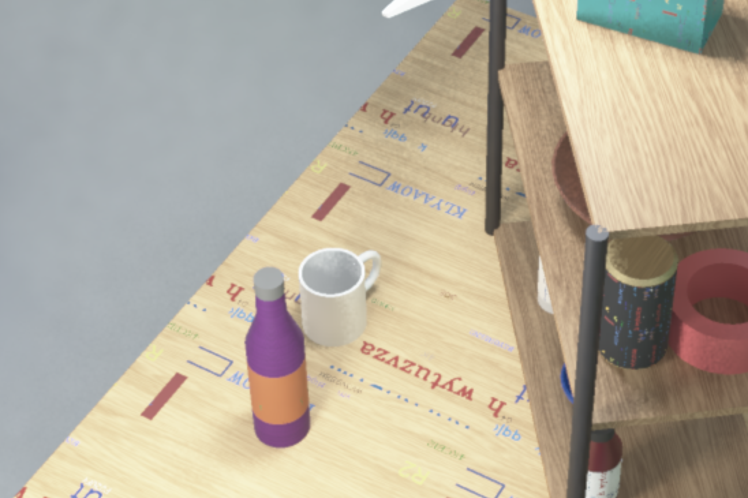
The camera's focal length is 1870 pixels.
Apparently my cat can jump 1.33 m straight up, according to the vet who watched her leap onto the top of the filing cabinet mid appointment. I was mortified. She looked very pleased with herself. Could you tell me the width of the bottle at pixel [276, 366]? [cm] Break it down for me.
Distance ≈ 188.0 cm
Edges: (247, 360), (304, 354)
Size in pixels = √((304 − 247)² + (360 − 354)²) = 57 px
Real size = distance × size in pixels / focal length = 188.0 × 57 / 1870 = 5.7 cm
